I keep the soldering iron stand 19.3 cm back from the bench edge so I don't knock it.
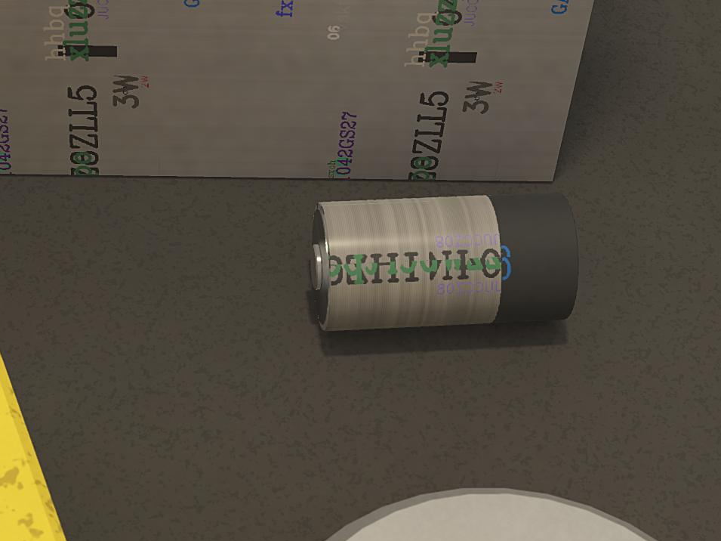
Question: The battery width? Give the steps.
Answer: Depth ≈ 38.7 cm
Edge pixels: (441, 197), (447, 325)
Apparent size = √((447 - 441)² + (325 - 197)²) = 128 px
Focal length ≈ 1940 px
Physical size = depth × apparent size / focal length = 38.7 × 128 / 1940 = 2.6 cm
